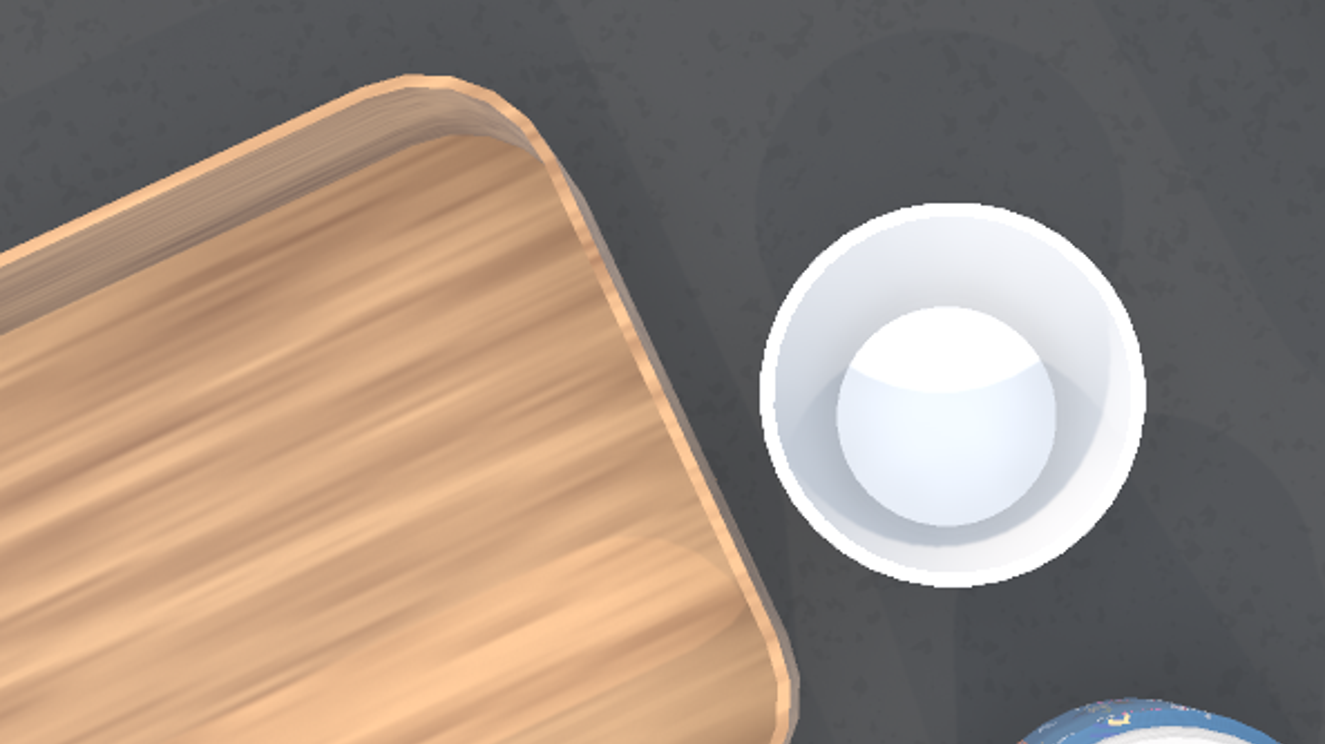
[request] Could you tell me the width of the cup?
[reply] Approx. 8.7 cm
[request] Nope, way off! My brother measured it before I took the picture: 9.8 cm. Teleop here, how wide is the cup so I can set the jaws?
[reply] 9.8 cm
